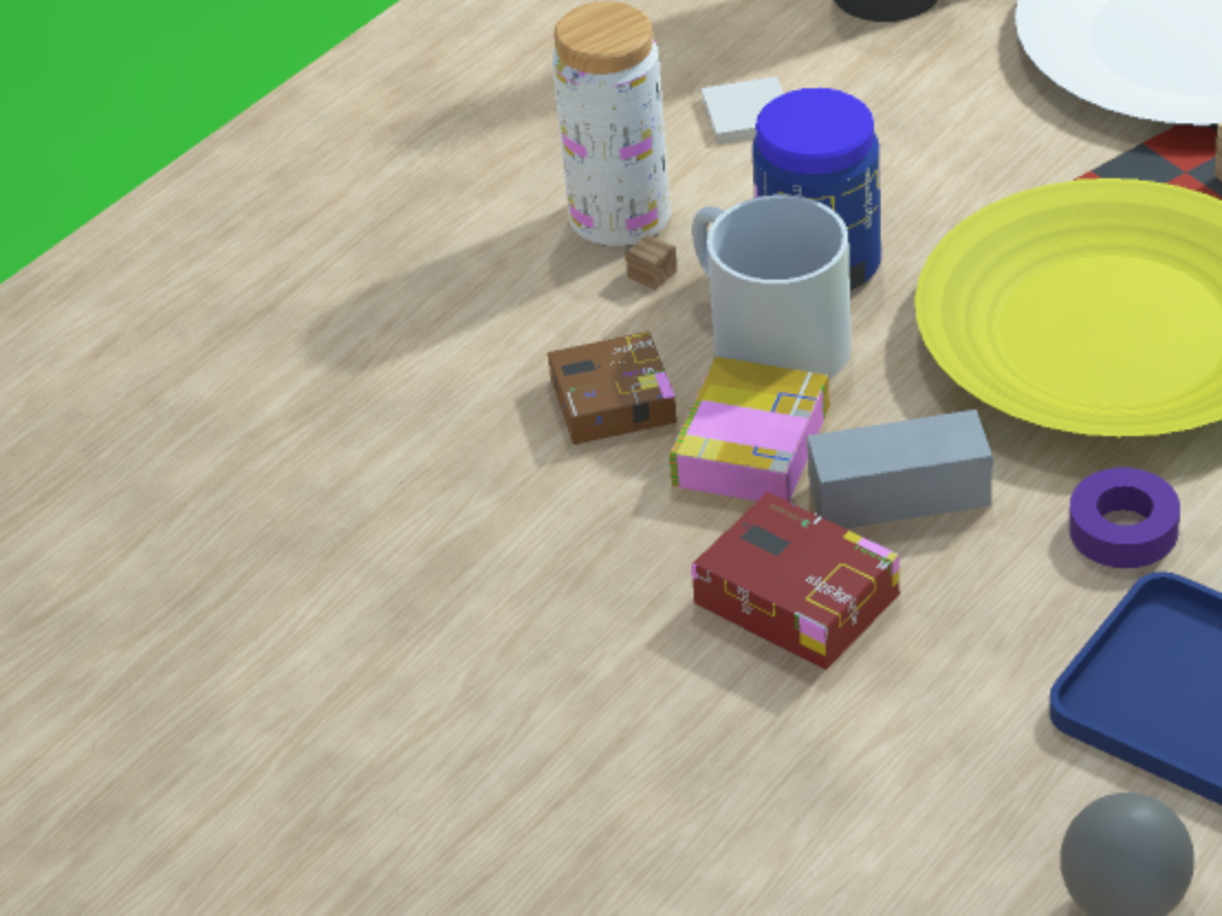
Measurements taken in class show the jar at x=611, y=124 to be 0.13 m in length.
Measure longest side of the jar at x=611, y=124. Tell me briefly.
You said it's 0.13 m.

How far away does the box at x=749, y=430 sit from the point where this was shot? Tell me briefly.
1.51 m.

